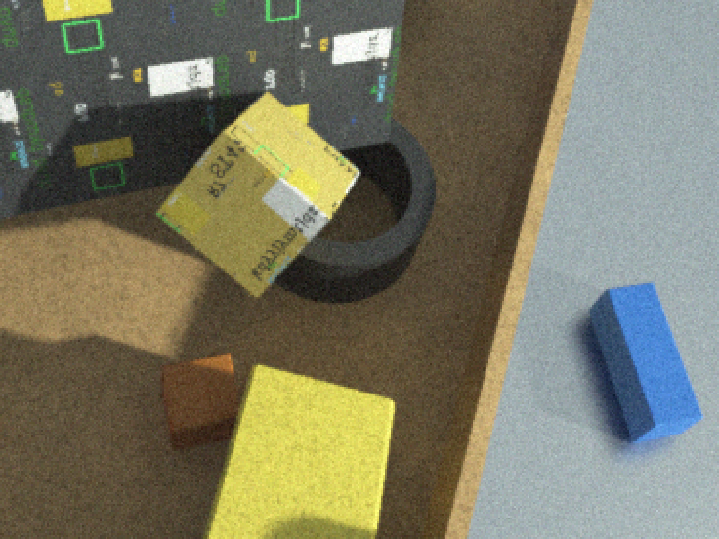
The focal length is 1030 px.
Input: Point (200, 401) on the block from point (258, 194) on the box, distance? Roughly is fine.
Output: 11 centimeters
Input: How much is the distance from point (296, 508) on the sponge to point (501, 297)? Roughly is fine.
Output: 15 centimeters
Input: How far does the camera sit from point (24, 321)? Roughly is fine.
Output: 54 centimeters
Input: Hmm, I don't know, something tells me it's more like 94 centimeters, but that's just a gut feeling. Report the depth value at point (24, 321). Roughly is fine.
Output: 54 centimeters
